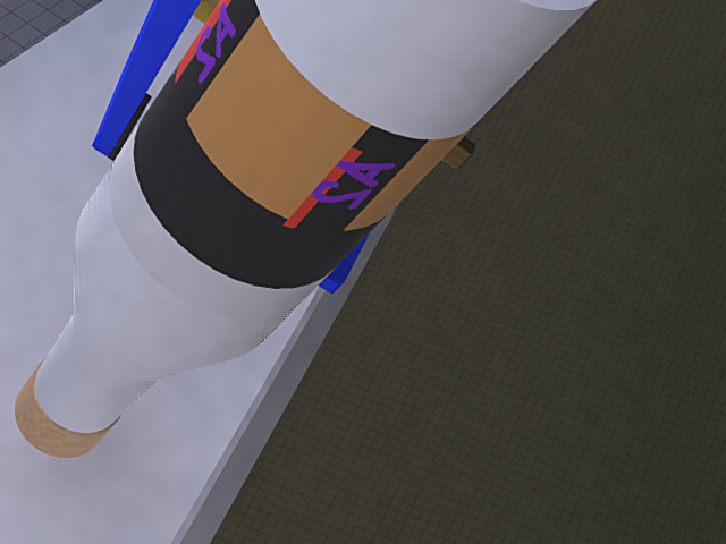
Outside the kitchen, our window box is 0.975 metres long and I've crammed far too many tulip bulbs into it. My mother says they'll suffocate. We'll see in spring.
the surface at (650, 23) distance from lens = 1.791 metres
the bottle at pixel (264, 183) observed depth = 0.255 metres
